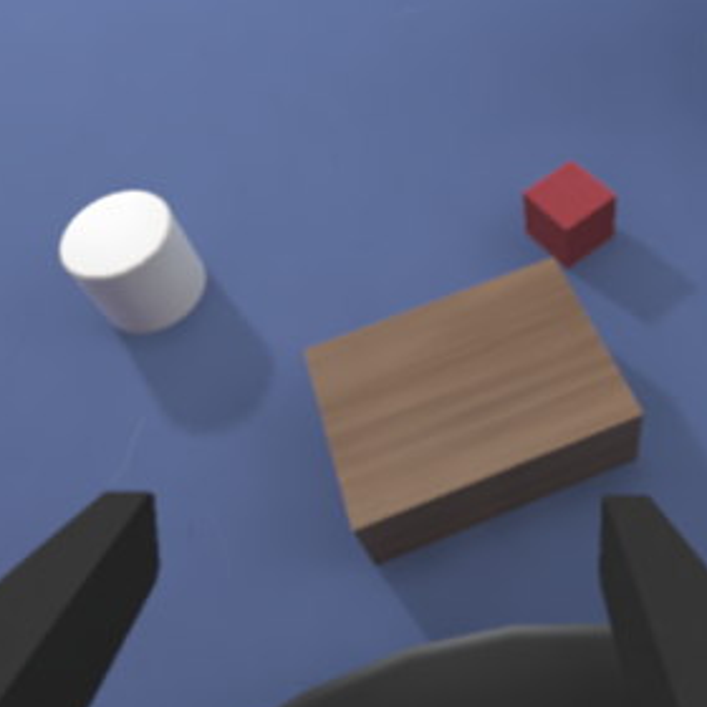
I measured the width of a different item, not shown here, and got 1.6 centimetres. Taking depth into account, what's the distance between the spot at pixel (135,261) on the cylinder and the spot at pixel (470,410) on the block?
About 11.4 centimetres.
